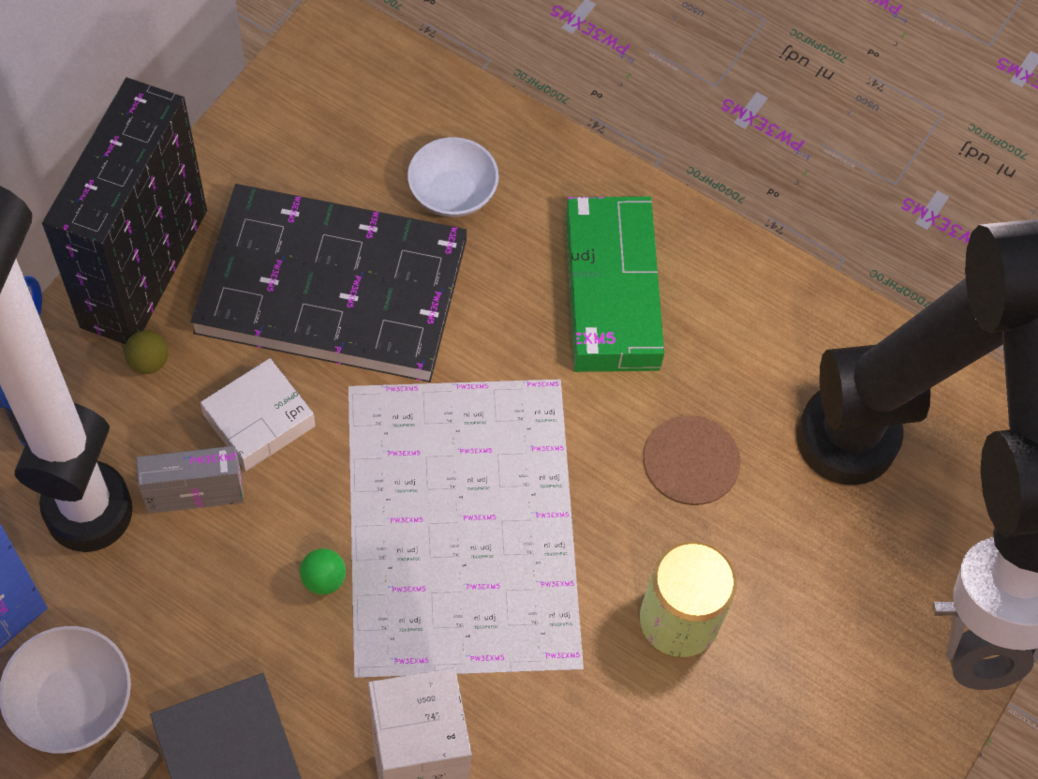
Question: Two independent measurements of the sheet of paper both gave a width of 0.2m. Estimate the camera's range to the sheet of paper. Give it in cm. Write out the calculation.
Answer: Real size: about 20.0 cm (from the question)
Endpoints: (352, 531), (572, 523)
Size in pixels = sqrt((572 - 352)^2 + (531 - 523)^2) = 220 px
Focal length: about 1800 px
Distance = focal length * real size / size in pixels = 1800 * 20.0 / 220 = 163.6 cm
